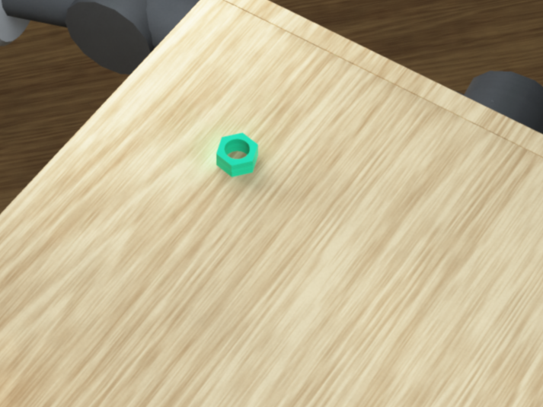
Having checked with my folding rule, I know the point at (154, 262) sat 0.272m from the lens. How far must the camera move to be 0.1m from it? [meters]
0.172m
